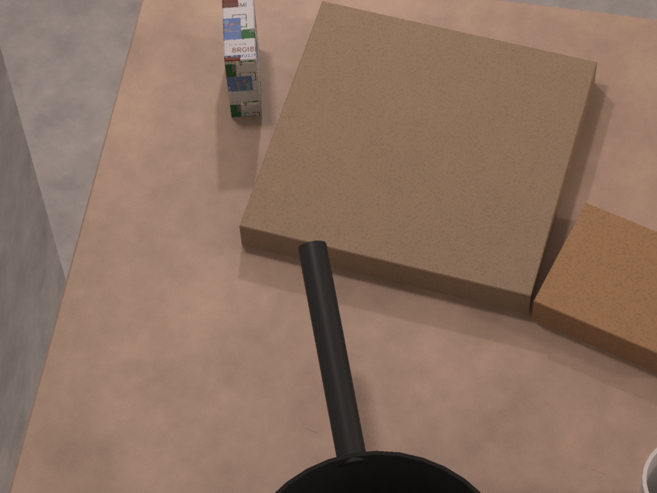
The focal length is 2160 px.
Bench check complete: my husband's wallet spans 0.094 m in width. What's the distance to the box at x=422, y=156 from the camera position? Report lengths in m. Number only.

1.79

